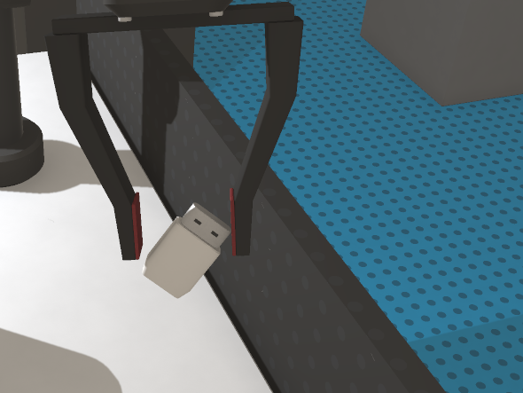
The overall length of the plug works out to 39 millimetres.
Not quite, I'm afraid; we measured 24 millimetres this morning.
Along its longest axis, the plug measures 24 millimetres.
